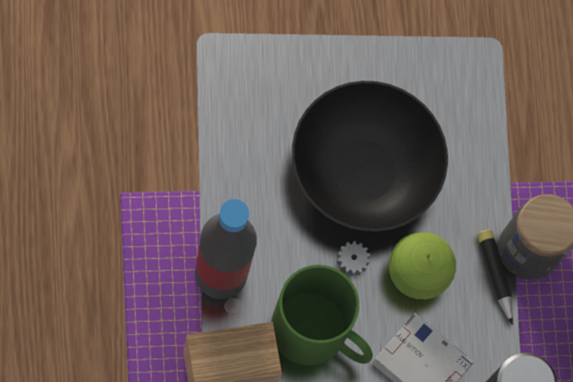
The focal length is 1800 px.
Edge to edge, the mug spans 0.3 ft.
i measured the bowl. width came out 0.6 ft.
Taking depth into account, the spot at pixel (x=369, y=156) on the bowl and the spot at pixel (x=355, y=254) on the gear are 0.4 ft apart.
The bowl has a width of 0.6 ft.
